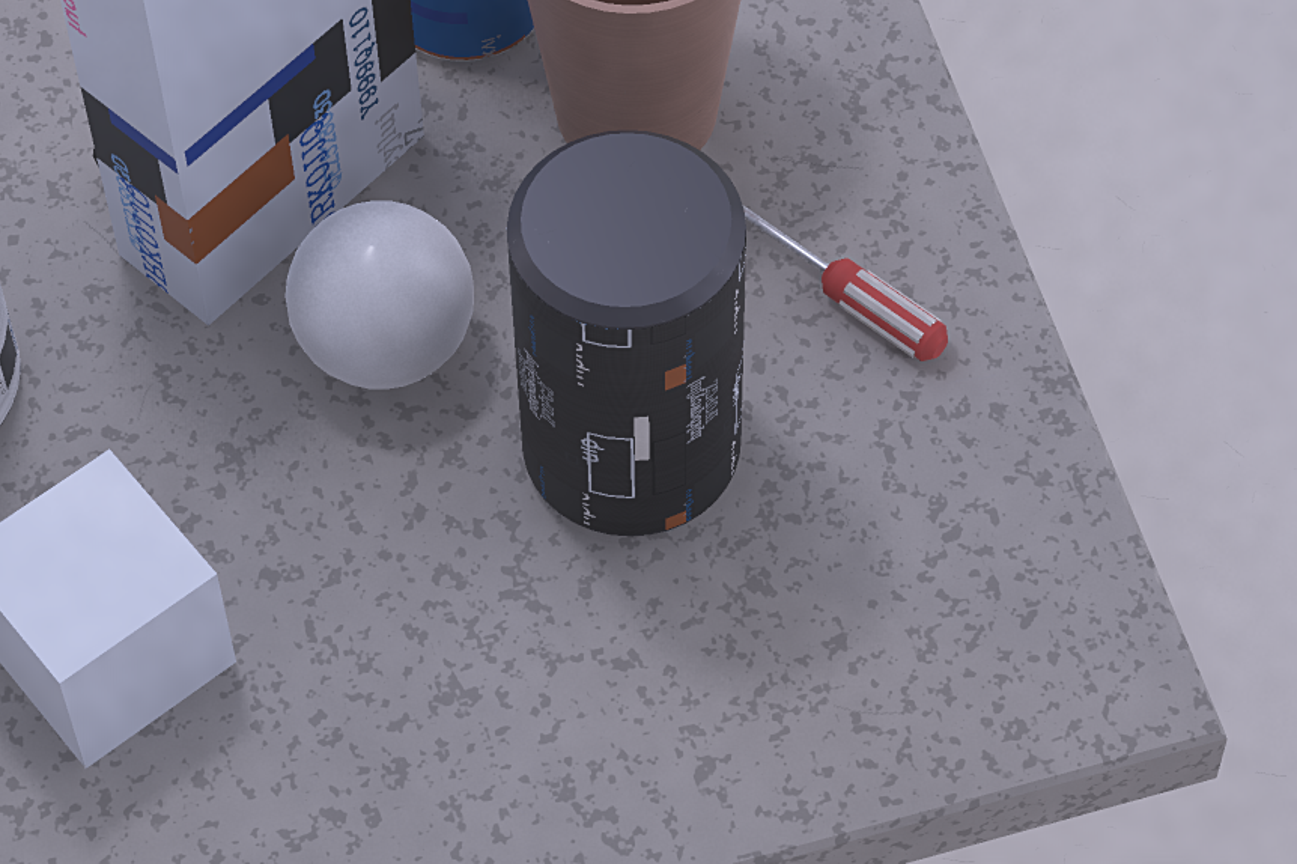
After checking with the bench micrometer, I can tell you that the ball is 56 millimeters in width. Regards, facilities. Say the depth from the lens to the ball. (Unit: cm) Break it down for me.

Actual span = 5.6 cm (given)
Opposite edges: (313, 361), (446, 228)
Apparent span = √((446 − 313)² + (361 − 228)²) = 188 px
Focal length ≈ 3550 px
Depth = focal length × actual span / apparent span = 3550 × 5.6 / 188 = 105.7 cm
